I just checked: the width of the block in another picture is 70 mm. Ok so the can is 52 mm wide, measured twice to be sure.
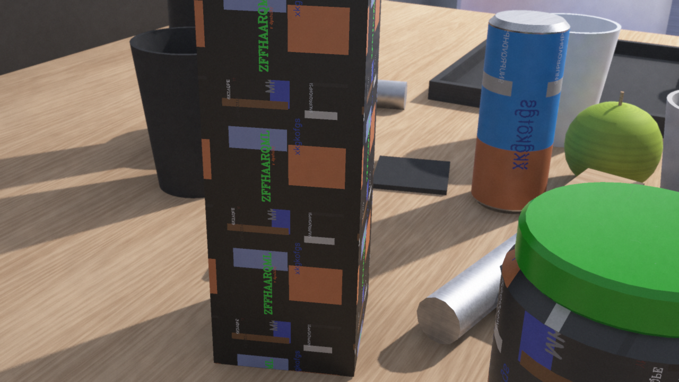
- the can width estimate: 52 mm
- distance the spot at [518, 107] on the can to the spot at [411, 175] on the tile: 114 mm
